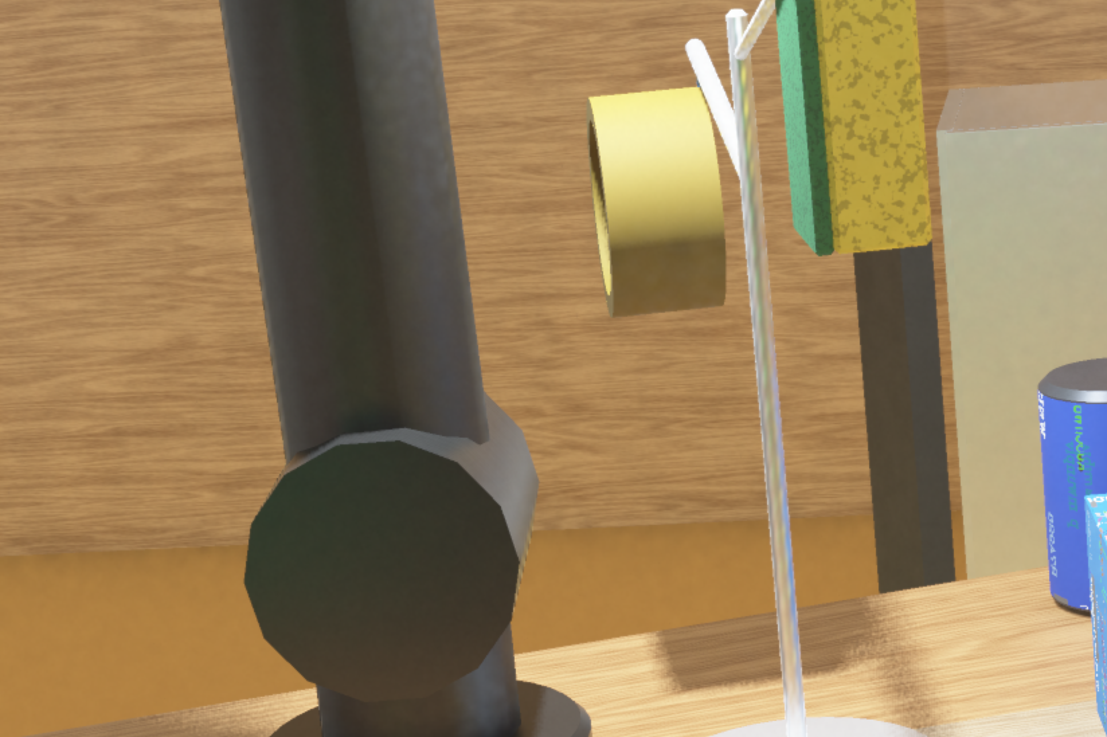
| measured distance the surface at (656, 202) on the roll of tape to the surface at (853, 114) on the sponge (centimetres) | 26.9 |
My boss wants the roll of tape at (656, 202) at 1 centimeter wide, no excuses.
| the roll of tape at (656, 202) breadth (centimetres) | 5.3 |
